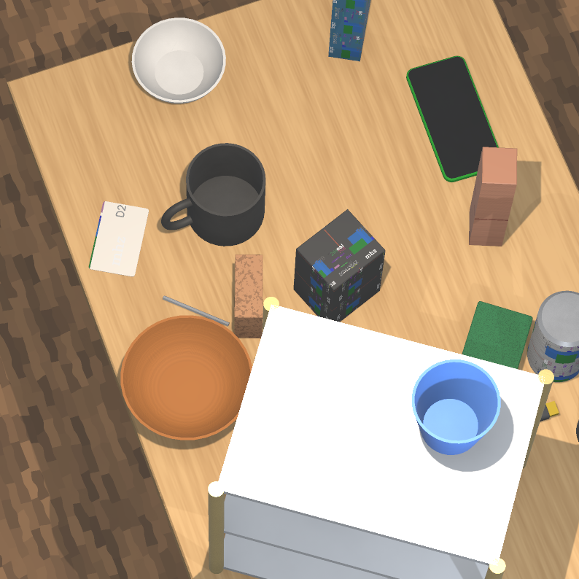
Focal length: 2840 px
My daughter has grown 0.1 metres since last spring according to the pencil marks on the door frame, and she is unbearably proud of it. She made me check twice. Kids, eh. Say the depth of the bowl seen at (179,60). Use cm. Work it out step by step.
Physical size ≈ 10.4 cm
Edges: (147, 91), (210, 28)
Apparent size = √((210 - 147)² + (91 - 28)²) = 89 px
Distance = focal length × physical size / apparent size = 2840 × 10.4 / 89 = 331.9 cm
